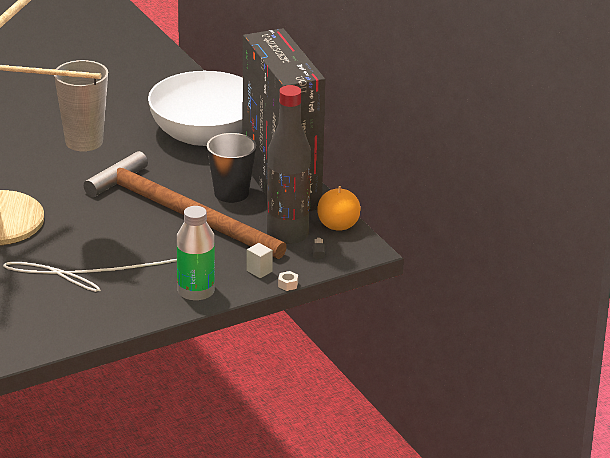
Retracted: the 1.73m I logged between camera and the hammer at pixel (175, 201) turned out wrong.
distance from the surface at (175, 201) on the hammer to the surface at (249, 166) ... 0.12m
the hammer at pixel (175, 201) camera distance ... 2.98m
